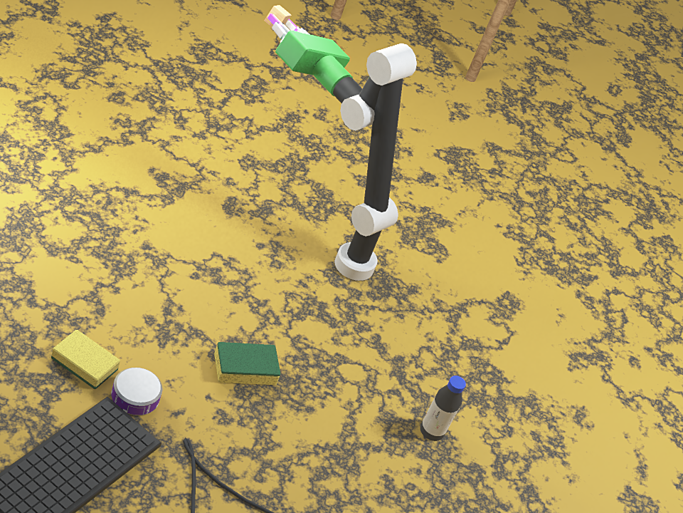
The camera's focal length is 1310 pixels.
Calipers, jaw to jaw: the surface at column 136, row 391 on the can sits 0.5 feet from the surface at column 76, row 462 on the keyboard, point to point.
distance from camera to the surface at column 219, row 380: 6.8 feet
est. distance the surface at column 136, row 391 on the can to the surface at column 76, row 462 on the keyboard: 0.5 feet
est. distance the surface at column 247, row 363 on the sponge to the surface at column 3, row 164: 1.9 feet
